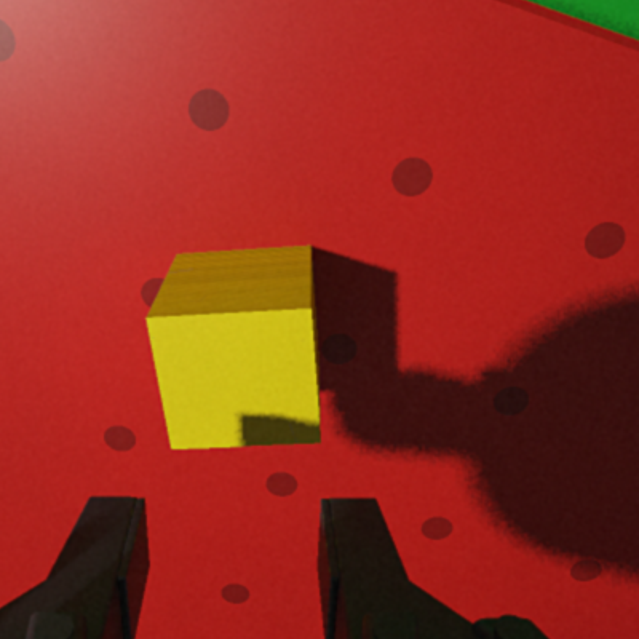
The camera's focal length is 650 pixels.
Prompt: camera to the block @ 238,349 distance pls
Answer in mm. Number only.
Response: 130

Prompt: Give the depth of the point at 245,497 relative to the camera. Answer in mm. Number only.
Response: 192

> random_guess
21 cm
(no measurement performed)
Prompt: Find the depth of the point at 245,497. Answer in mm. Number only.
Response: 192

